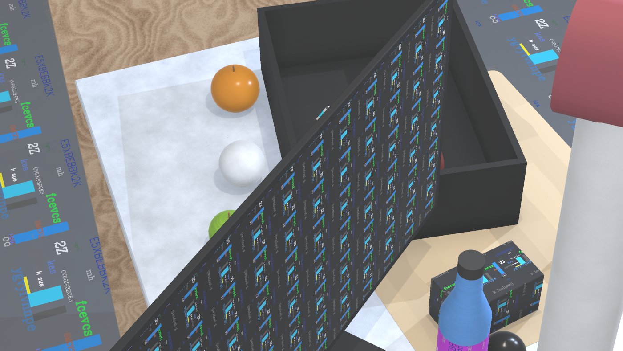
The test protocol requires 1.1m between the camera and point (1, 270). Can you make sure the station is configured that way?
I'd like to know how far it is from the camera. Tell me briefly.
The camera is separated from point (1, 270) by 2.81m.

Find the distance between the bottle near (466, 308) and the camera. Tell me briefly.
The z-distance from the camera to the bottle near (466, 308) is 1.37m.

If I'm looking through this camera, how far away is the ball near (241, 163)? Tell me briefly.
The ball near (241, 163) sits 1.7m from the camera.

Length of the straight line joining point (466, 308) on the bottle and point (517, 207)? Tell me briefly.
From point (466, 308) on the bottle to point (517, 207) it is 0.33m.

